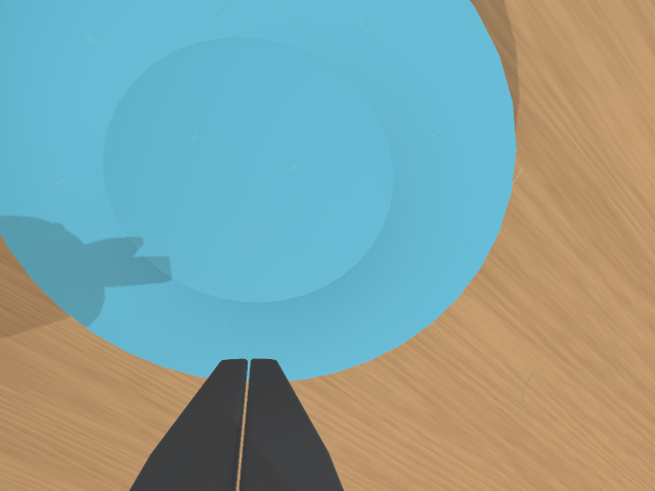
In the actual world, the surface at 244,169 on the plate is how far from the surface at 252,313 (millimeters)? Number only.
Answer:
76
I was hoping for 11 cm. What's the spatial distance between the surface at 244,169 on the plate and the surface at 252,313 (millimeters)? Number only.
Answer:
76
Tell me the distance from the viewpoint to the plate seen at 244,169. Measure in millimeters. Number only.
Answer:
197
